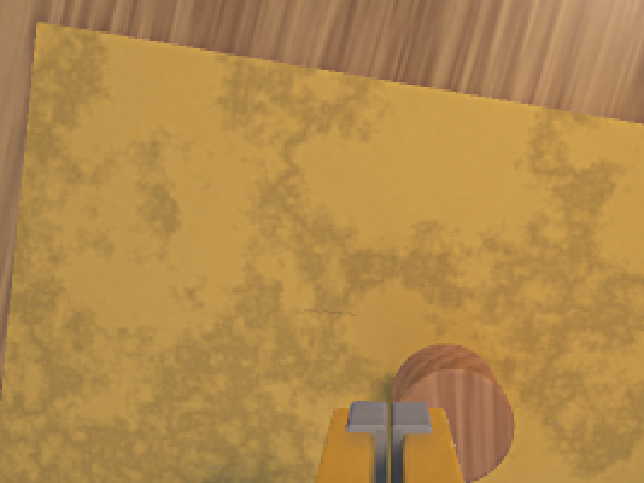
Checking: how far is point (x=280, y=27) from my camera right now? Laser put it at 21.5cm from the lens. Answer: 21.5cm
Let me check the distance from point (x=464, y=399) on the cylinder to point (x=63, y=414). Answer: 14.4cm
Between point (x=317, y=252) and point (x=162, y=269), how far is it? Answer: 5.5cm
